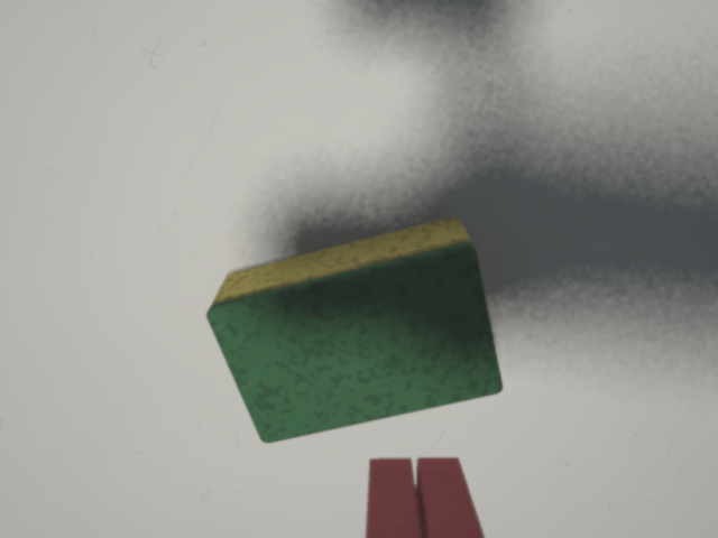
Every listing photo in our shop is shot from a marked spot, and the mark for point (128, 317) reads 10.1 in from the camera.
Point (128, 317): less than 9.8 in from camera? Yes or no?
No.
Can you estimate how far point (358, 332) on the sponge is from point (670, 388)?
Around 6.7 in.
